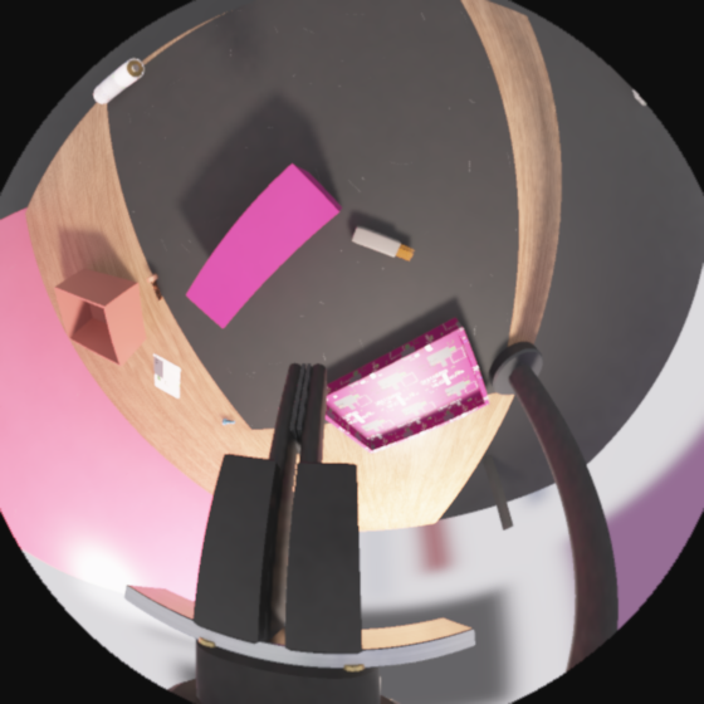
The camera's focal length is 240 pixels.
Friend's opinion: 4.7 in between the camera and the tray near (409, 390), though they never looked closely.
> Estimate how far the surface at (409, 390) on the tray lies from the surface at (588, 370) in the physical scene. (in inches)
75.9
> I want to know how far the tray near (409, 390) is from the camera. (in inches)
12.6
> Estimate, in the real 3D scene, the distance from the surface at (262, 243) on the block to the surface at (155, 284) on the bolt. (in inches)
7.2
